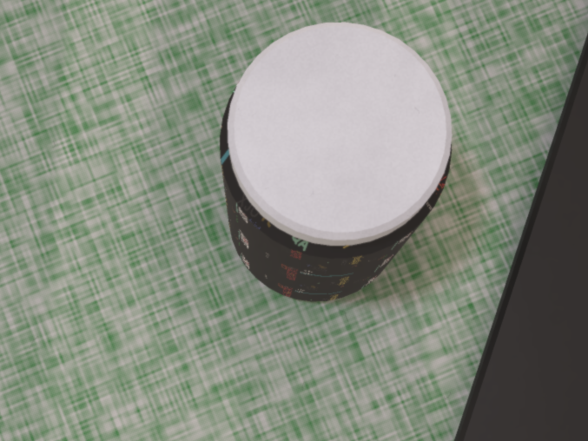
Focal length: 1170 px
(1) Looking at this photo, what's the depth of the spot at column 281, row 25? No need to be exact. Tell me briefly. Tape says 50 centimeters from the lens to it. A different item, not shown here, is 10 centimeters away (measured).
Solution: Along the camera's viewing axis, the spot at column 281, row 25 is 50 centimeters out.
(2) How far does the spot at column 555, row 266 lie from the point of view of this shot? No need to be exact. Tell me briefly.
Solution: In camera coordinates, the spot at column 555, row 266 has a depth of 47 centimeters.
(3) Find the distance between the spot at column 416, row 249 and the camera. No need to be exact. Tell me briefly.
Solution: The spot at column 416, row 249 sits 48 centimeters from the camera.
